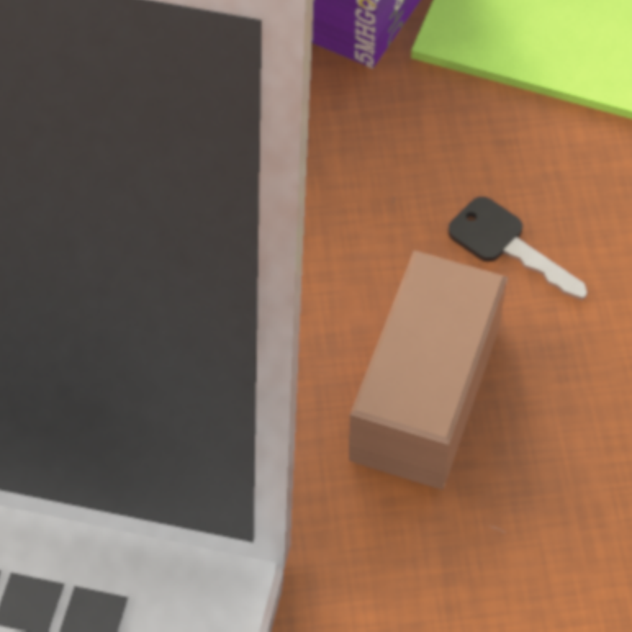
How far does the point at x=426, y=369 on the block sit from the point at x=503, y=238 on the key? 7.9 cm
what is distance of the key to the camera 59.4 cm
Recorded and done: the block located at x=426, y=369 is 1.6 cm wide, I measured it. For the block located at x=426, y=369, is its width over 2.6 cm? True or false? false
